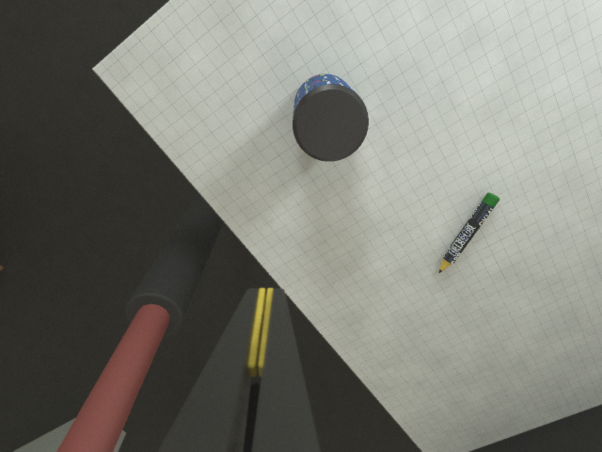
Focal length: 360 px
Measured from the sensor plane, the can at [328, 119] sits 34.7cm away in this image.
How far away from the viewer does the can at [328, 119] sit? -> 34.7cm
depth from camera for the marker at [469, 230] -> ~50.9cm
